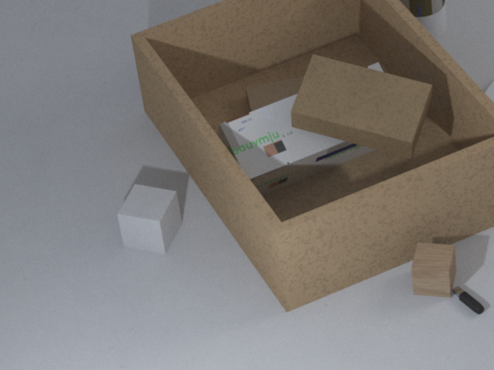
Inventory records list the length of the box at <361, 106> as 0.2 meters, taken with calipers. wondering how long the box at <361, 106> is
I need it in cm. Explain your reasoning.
True size ≈ 20.0 cm (given)
Answer: 20.0 cm
